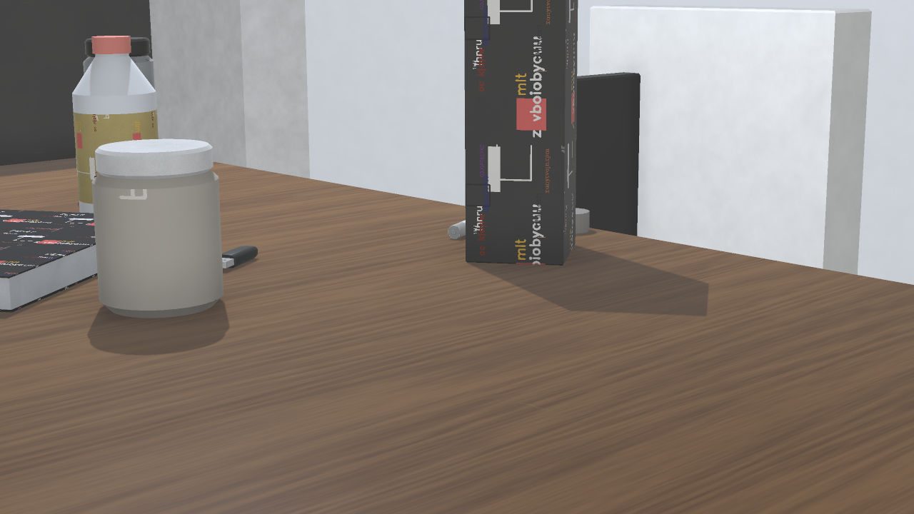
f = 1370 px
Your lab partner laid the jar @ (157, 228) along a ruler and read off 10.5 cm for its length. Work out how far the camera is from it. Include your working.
Actual size = 10.5 cm (given)
Opposite edges: (153, 139), (161, 317)
Size in the image = sqrt((161 - 153)^2 + (317 - 139)^2) = 178 px
Distance = focal length * actual size / size in the image = 1370 * 10.5 / 178 = 80.8 cm
